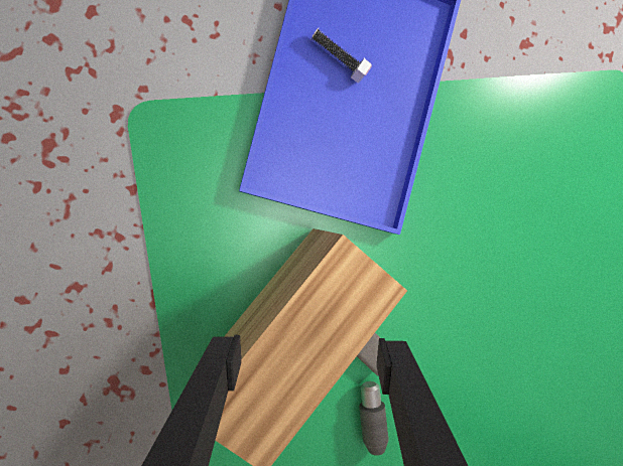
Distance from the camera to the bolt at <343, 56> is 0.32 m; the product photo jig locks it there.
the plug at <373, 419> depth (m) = 0.338
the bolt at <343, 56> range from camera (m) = 0.32
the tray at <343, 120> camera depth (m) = 0.336
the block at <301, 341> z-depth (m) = 0.255
